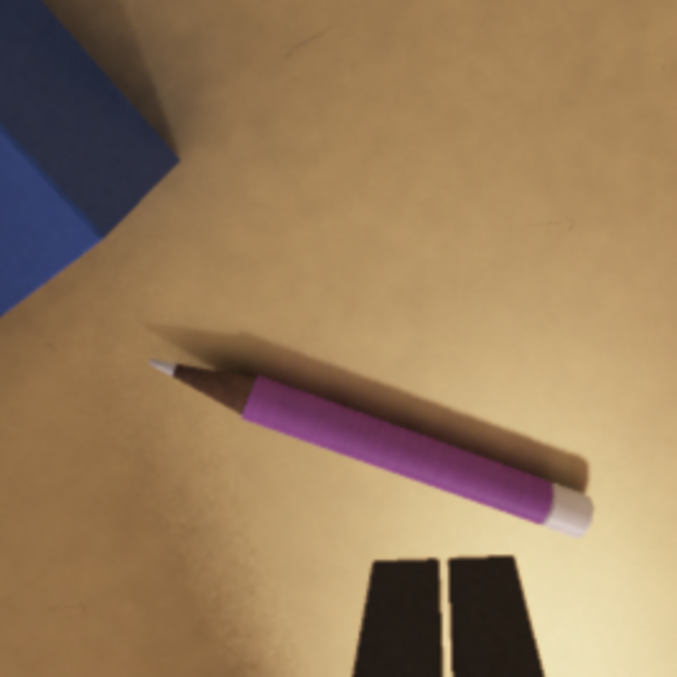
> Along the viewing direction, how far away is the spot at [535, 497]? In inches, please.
10.2
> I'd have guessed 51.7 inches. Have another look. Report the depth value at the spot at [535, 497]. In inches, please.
10.2
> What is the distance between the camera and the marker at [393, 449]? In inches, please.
10.1
